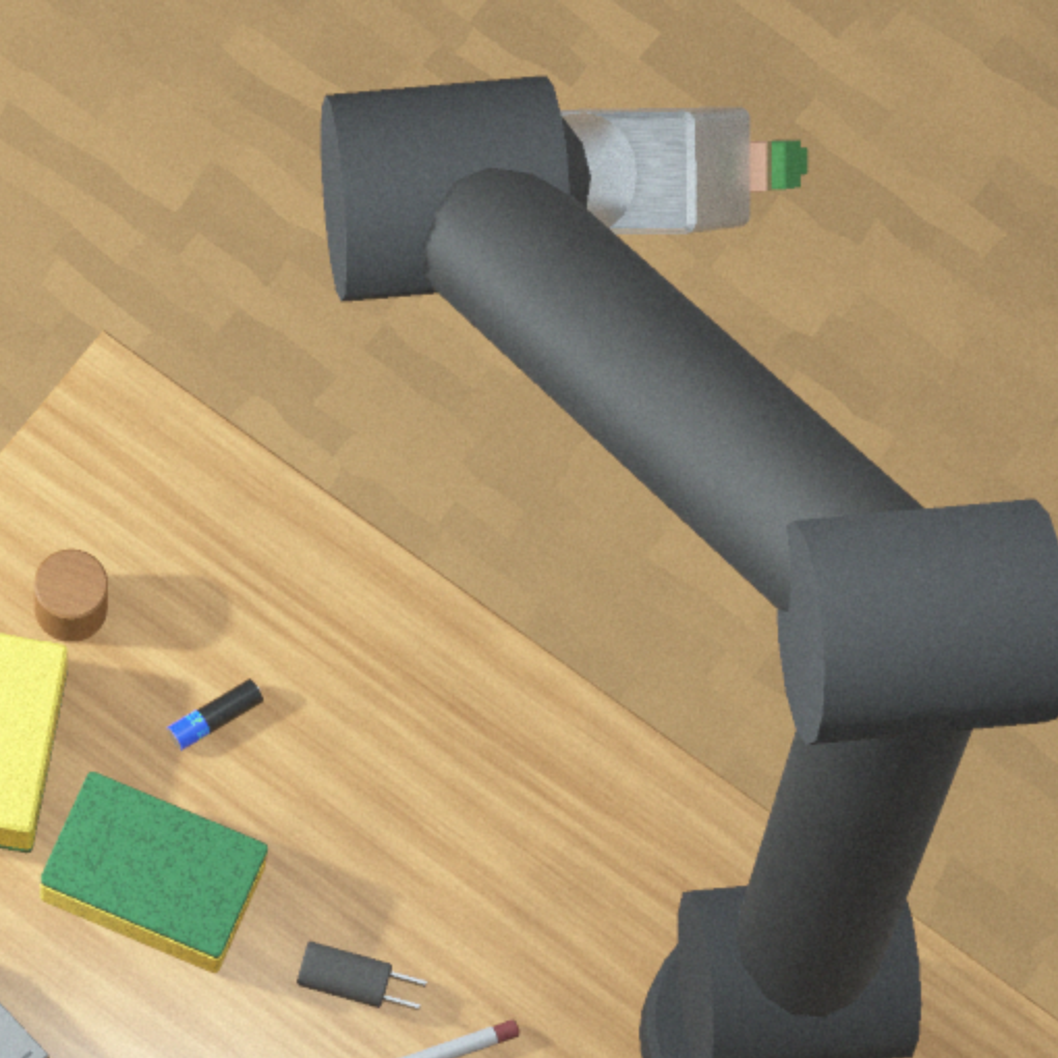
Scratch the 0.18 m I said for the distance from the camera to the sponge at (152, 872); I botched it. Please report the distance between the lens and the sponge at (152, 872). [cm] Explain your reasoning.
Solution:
Physical size ~ 7.1 cm
Edges: (125, 936), (179, 808)
Size in the image = sqrt((179 - 125)**2 + (936 - 808)**2) = 139 px
Focal length ~ 4380 px
Distance = focal length * physical size / size in the image = 4380 * 7.1 / 139 = 223.7 cm
